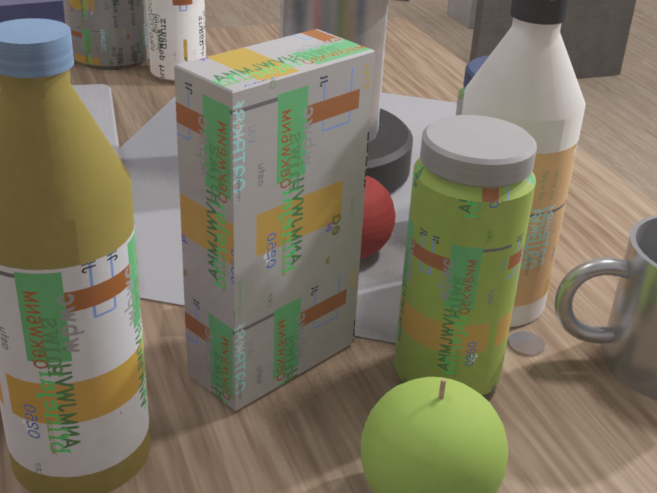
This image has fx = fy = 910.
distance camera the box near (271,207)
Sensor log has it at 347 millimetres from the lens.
347 millimetres
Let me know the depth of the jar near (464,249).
349 millimetres
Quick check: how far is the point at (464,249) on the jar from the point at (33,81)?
166 millimetres
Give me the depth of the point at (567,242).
518 millimetres
